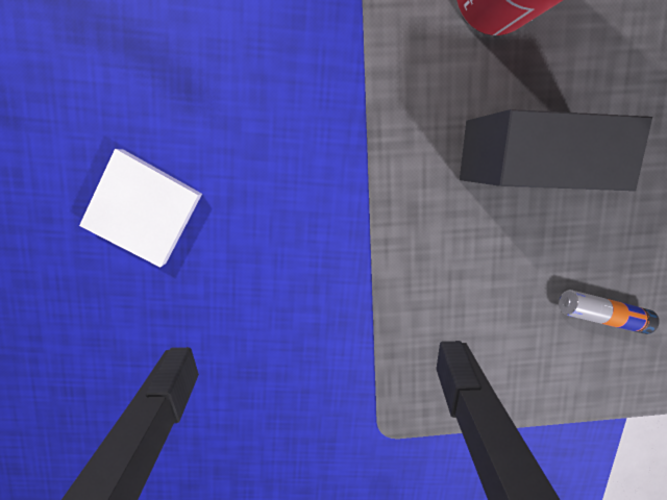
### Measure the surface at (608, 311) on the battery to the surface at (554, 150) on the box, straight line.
5.5 inches.

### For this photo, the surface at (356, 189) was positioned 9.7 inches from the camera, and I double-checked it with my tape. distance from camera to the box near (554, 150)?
7.5 inches.

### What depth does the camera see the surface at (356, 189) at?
9.7 inches.

